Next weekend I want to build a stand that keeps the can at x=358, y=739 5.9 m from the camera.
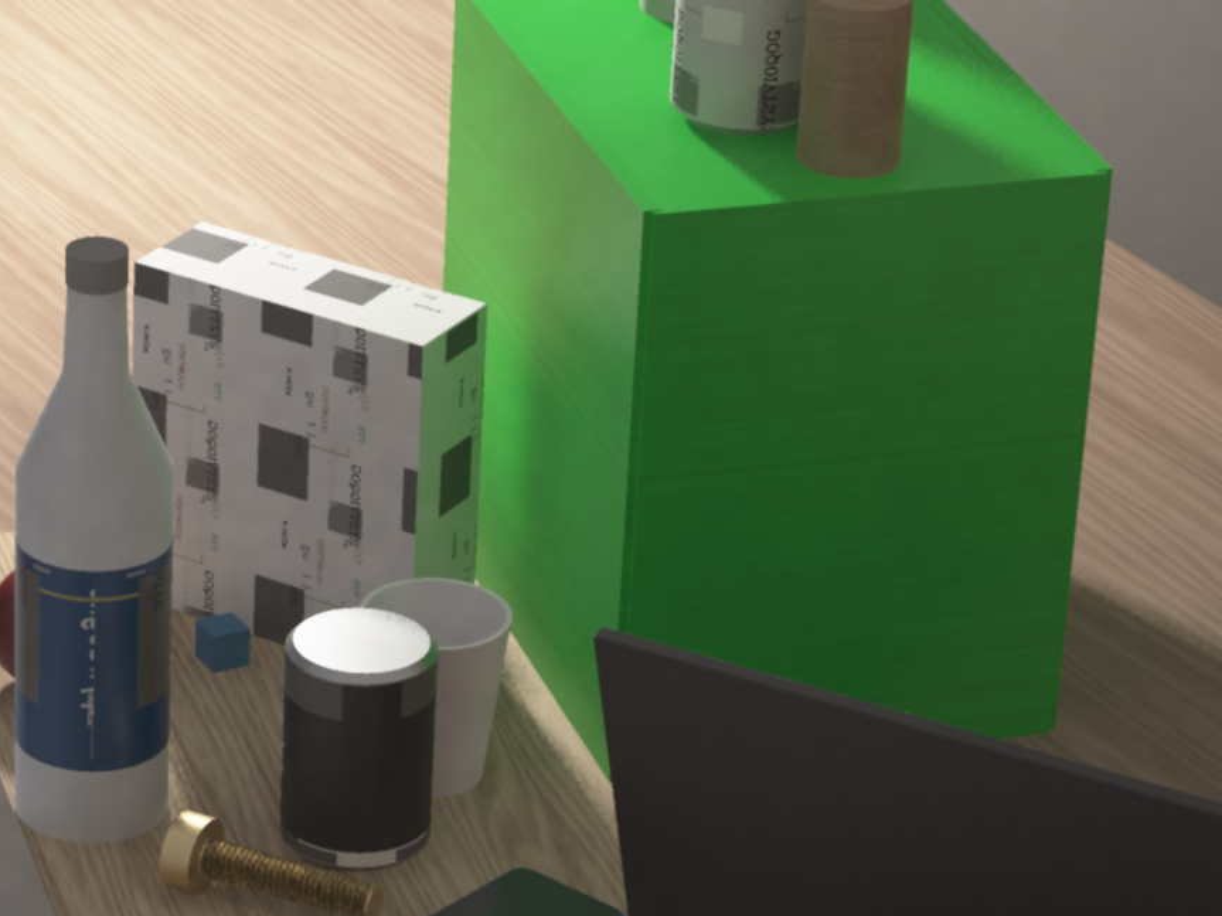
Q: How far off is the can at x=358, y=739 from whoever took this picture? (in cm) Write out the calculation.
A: Physical size ≈ 7.3 cm
Endpoints: (282, 737), (433, 742)
Size in pixels = √((433 − 282)² + (742 − 737)²) = 151 px
Focal length ≈ 5640 px
Depth = focal length × physical size / size in pixels = 5640 × 7.3 / 151 = 272.7 cm
